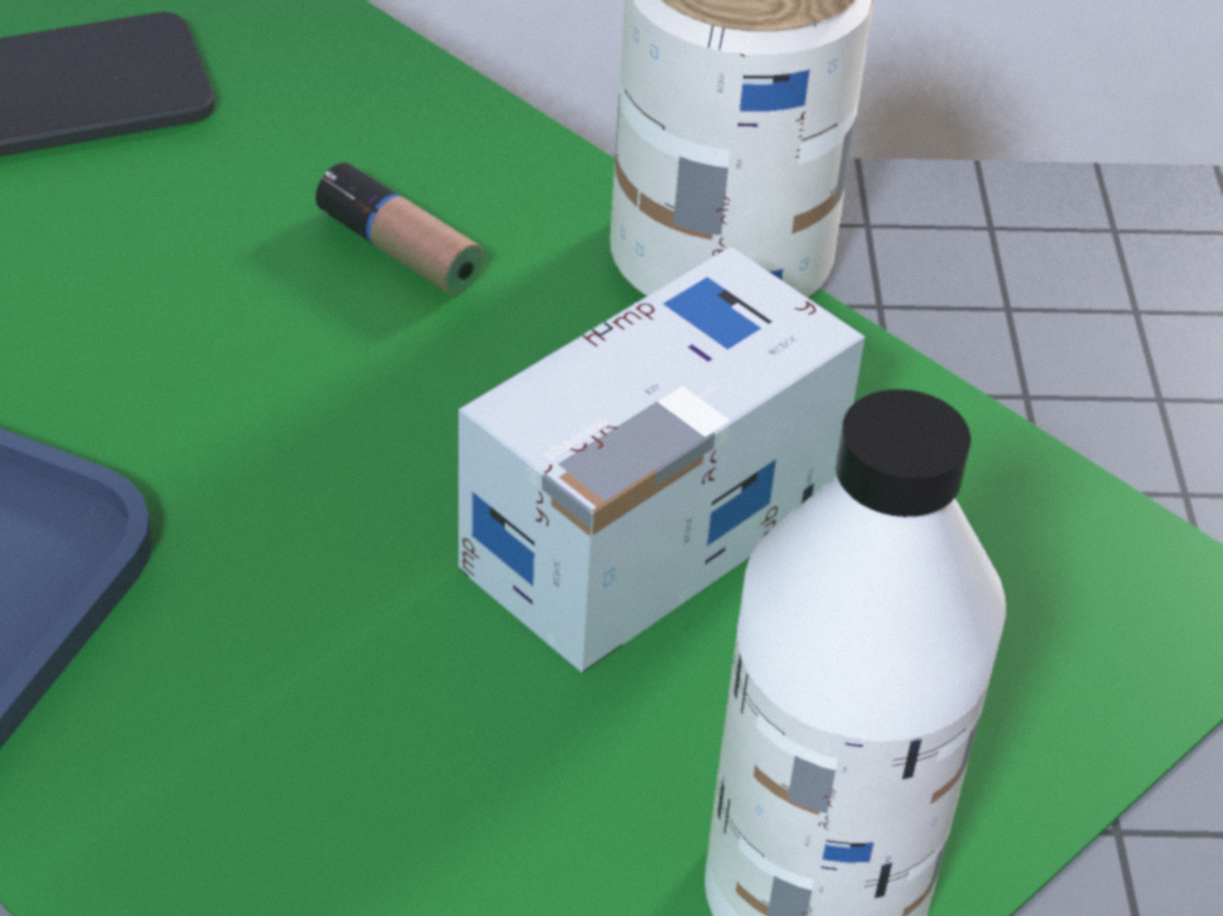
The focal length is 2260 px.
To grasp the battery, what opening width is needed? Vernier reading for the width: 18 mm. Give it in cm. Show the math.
True size = 1.8 cm (from the question)
So the width is 1.8 cm.
